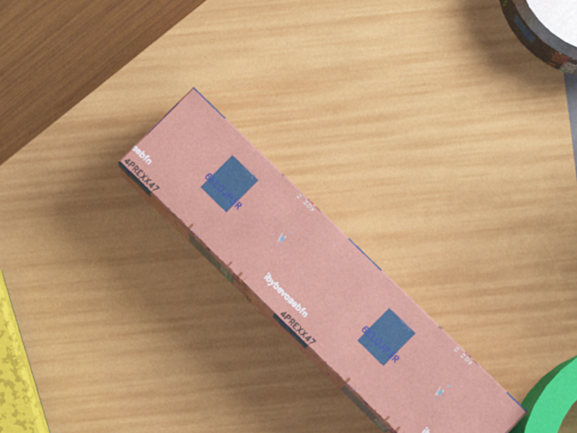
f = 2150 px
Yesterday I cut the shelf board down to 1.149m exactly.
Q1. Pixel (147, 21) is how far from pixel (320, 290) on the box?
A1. 0.127m

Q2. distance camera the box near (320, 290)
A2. 0.845m

